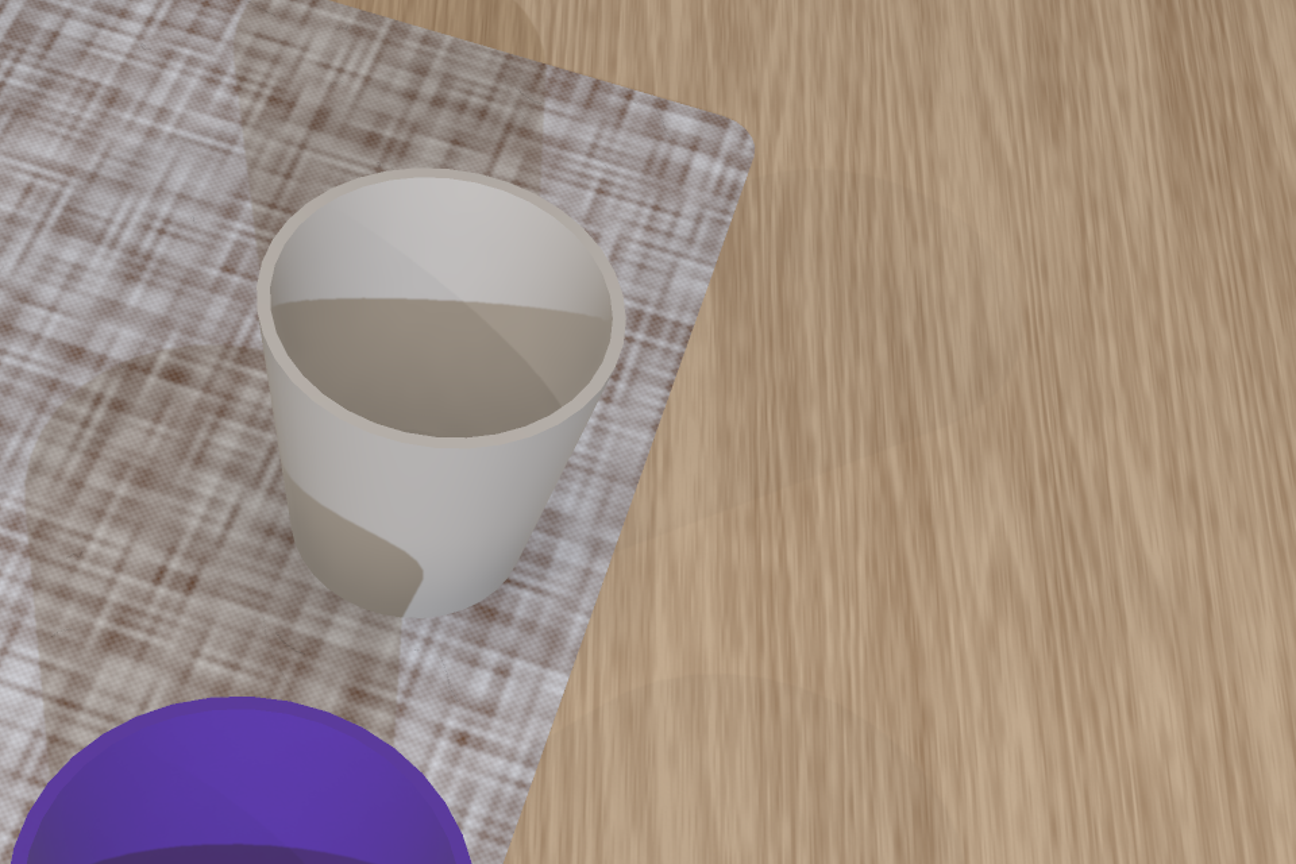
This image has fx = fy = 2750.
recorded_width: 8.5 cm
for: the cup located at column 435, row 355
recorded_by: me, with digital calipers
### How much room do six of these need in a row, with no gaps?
51 cm

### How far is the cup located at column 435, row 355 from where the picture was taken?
roughly 73.9 cm

